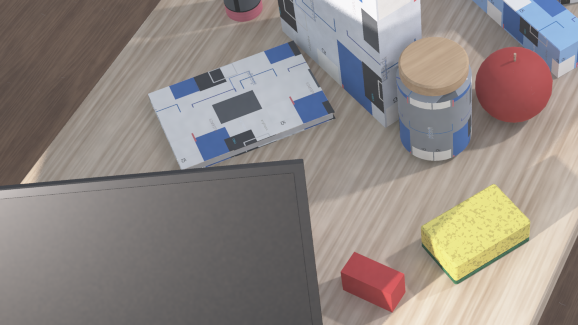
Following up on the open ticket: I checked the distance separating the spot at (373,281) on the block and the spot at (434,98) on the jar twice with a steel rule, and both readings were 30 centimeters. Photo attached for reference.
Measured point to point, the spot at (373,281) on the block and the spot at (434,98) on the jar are 30 centimeters apart.
